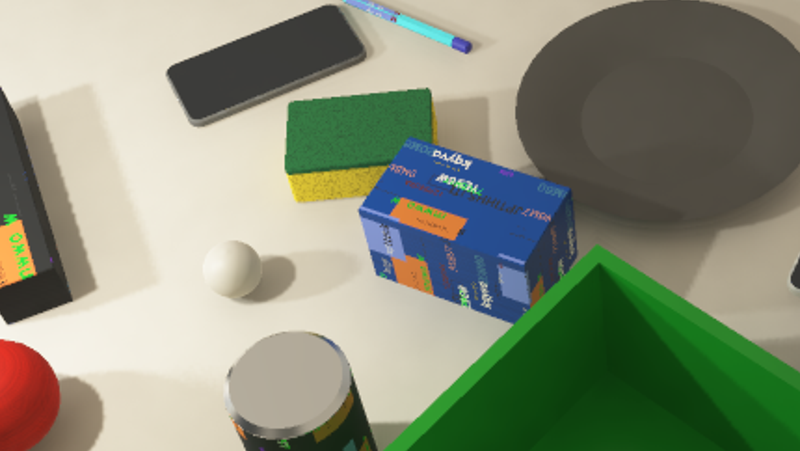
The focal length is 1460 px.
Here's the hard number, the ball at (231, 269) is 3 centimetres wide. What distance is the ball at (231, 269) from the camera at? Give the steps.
Real span = 3.0 cm (from the question)
Opposite edges: (212, 249), (252, 288)
Apparent span = sqrt((252 - 212)^2 + (288 - 249)^2) = 56 px
Depth = focal length * real span / apparent span = 1460 * 3.0 / 56 = 78.2 cm
